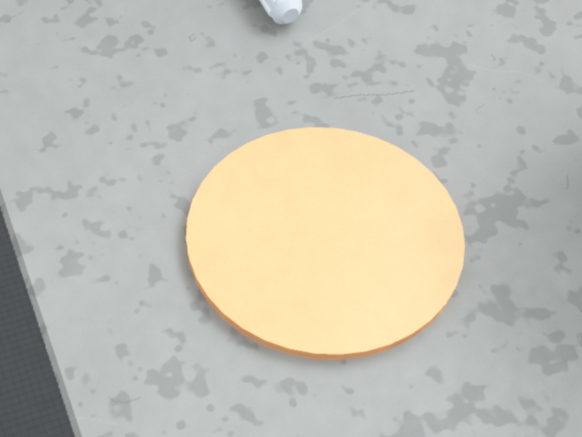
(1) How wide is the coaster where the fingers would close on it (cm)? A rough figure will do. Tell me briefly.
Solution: Close to 10 centimeters.
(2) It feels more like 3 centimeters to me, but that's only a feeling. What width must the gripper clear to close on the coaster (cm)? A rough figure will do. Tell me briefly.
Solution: Probably around 10 centimeters.
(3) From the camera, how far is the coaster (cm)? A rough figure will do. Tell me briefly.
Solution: Somewhere near 34 centimeters.
